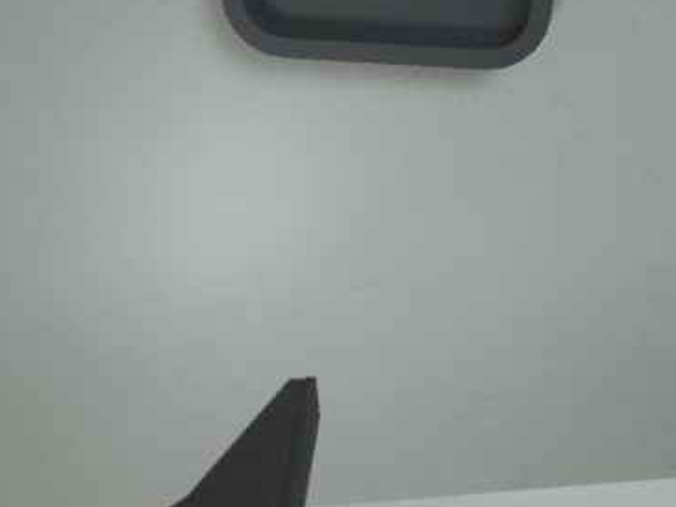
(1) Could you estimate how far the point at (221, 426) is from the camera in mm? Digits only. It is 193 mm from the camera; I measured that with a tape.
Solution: 193
